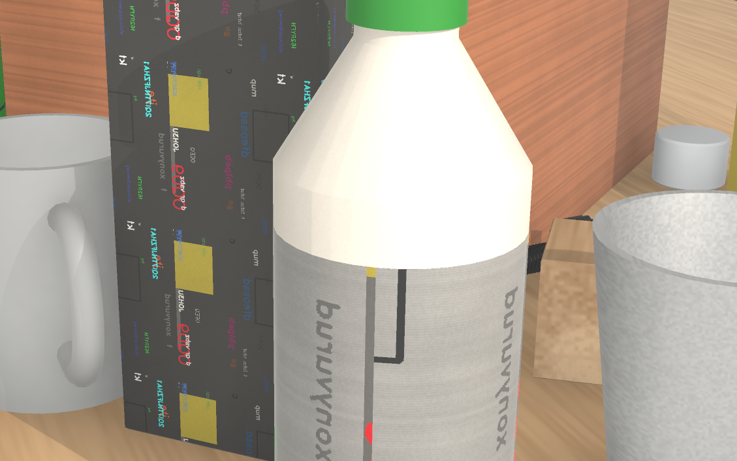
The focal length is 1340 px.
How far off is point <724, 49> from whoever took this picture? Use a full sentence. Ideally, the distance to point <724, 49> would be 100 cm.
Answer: The distance from the camera to point <724, 49> is 101.6 cm.
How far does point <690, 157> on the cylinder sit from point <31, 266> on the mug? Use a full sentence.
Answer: A straight line from point <31, 266> on the mug to point <690, 157> on the cylinder would be 37.3 cm long.
